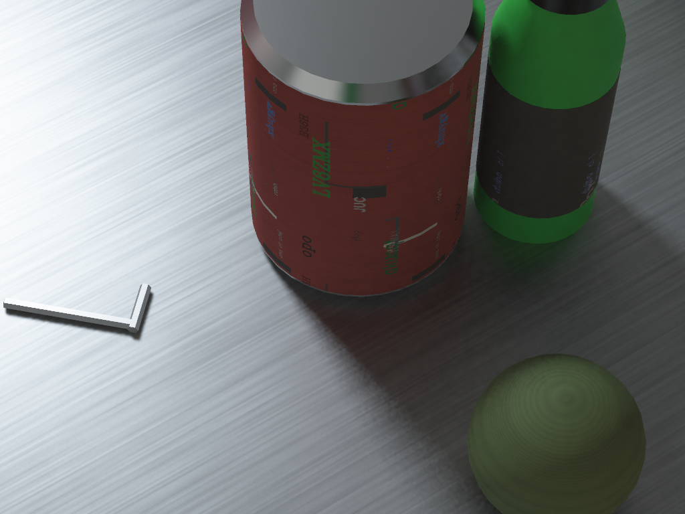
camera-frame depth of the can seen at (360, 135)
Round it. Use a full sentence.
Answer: The can seen at (360, 135) has a depth from the camera of 22 inches.
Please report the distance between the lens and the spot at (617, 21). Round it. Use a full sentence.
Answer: The spot at (617, 21) is at a depth of 22 inches.
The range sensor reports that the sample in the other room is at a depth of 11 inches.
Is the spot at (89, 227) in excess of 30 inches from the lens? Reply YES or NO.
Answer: NO
